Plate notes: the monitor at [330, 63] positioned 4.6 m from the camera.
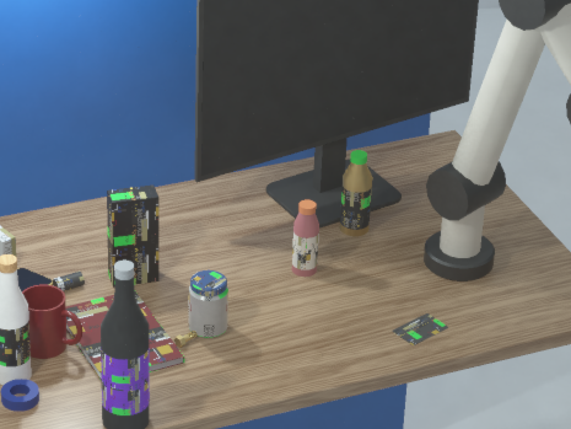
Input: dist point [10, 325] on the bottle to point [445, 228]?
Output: 1.03 m
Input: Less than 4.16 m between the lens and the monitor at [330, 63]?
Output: Nope
